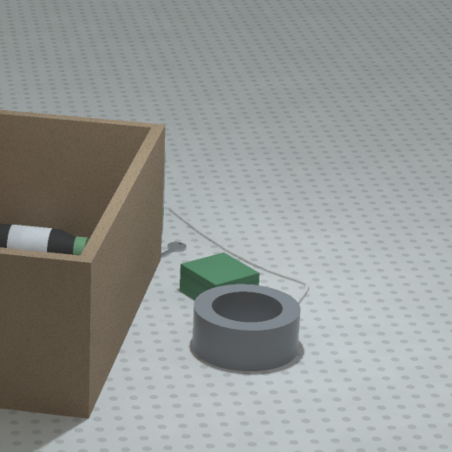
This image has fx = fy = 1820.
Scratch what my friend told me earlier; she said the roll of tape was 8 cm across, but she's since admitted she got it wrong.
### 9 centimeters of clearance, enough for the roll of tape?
No.

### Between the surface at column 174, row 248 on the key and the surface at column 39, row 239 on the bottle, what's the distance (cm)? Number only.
18

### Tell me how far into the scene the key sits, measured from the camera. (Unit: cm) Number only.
219

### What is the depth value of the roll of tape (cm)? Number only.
189

